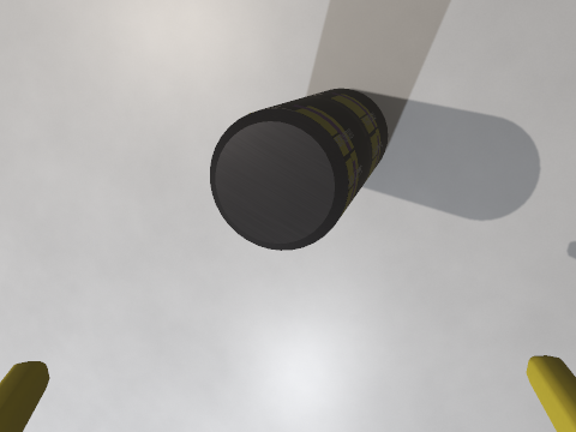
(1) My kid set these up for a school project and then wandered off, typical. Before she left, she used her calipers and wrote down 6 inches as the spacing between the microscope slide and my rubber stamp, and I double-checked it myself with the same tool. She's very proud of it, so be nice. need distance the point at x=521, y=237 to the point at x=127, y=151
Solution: 10 inches.
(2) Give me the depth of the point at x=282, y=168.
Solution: 8 inches.
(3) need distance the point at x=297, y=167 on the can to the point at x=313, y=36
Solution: 6 inches.
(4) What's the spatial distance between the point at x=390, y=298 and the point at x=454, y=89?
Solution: 5 inches.
